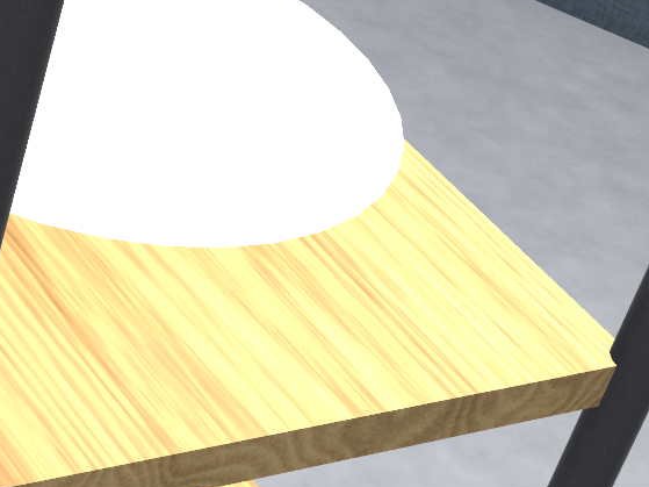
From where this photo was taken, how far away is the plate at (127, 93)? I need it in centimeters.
Approximately 78.4 cm.

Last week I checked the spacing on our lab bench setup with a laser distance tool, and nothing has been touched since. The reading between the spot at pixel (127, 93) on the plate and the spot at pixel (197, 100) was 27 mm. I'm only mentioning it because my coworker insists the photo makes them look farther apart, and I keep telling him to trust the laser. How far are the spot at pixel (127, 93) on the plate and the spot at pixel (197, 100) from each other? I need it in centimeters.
2.7 cm.

